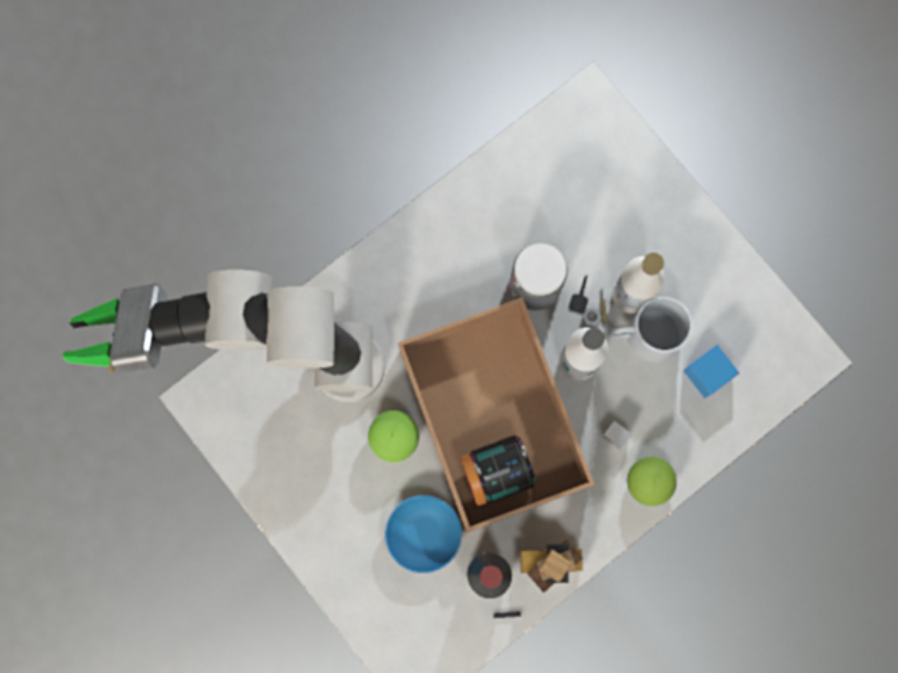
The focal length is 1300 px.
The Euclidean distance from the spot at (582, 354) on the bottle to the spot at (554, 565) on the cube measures 0.3 metres.
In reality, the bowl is 0.11 metres wide.
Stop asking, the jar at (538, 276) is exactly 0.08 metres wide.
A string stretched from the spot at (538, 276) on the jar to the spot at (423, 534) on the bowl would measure 0.44 metres.
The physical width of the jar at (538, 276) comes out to 0.08 metres.
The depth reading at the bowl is 2.01 metres.
